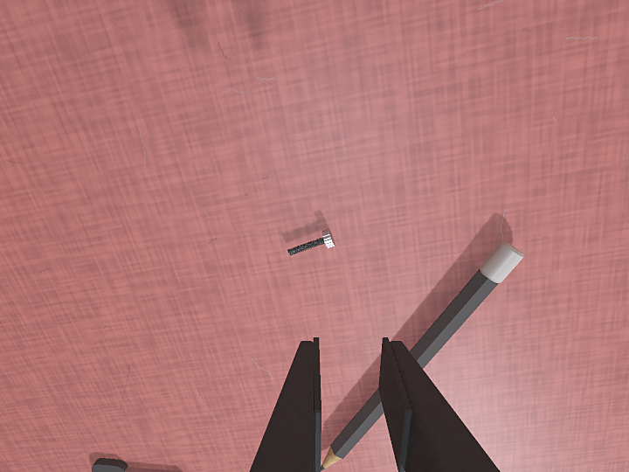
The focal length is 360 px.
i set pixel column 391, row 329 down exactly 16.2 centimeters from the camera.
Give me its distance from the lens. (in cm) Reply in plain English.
The distance from the camera to pixel column 391, row 329 is 16.2 centimeters.
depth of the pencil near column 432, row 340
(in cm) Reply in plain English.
The pencil near column 432, row 340 has a depth from the camera of 15.3 centimeters.
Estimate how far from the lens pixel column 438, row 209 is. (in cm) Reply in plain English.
The camera sees pixel column 438, row 209 at a depth of 14.1 centimeters.
